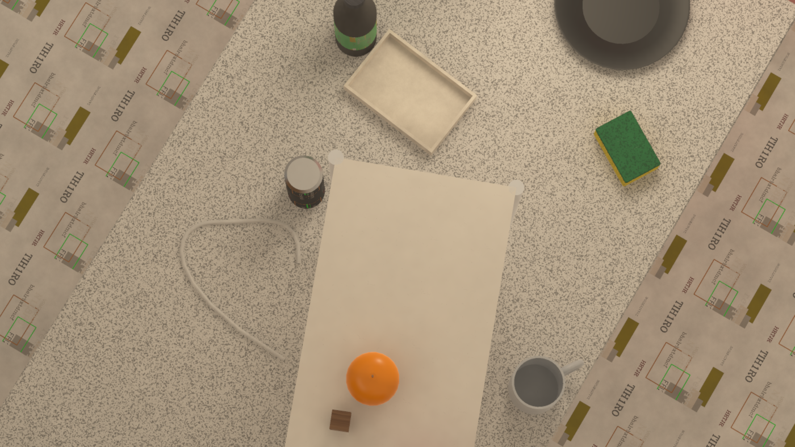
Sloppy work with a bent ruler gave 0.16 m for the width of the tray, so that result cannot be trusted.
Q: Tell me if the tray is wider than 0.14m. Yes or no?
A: No
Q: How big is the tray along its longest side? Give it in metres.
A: 0.16
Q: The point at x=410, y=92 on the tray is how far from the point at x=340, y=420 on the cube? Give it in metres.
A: 0.75
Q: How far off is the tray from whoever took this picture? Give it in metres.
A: 3.26
